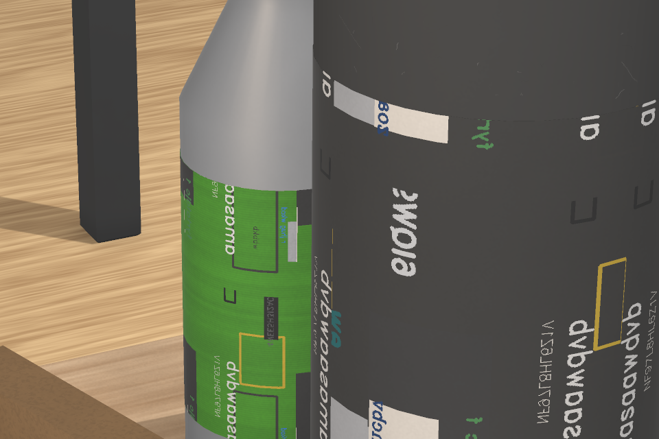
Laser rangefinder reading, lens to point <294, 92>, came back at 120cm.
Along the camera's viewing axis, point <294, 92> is 120cm out.
